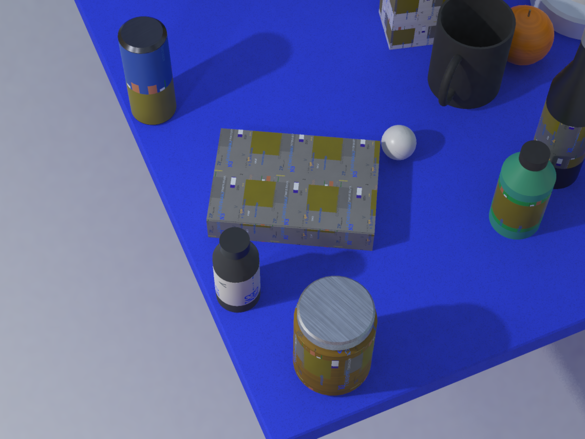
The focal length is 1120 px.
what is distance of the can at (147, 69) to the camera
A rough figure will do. That's 48 inches.
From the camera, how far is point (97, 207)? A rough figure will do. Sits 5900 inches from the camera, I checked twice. About 79 inches, going by the photo. Is 5900 inches a typo?
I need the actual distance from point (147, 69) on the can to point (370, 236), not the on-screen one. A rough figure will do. They're about 12 inches apart.
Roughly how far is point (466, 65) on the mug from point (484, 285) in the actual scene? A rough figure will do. About 10 inches apart.
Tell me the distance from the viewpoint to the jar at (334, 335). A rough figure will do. Depth: 41 inches.
